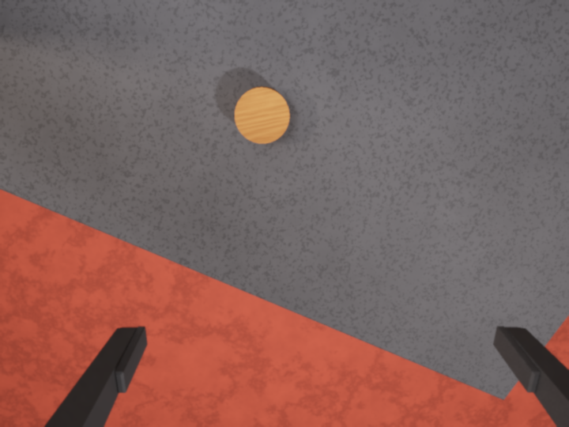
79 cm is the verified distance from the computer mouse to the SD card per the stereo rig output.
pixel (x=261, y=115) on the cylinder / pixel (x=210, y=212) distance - 10.6 cm
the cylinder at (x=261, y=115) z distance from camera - 35.7 cm
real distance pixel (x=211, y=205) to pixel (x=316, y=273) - 12.1 cm
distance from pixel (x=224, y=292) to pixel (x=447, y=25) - 113.8 cm
